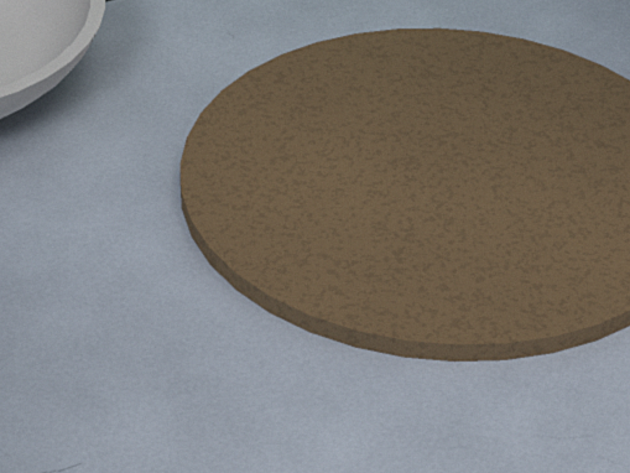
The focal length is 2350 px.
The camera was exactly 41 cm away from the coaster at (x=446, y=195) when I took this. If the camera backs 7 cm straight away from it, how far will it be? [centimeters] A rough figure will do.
48 cm
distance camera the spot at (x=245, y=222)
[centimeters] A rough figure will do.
40 cm
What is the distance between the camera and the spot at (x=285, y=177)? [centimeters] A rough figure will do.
41 cm
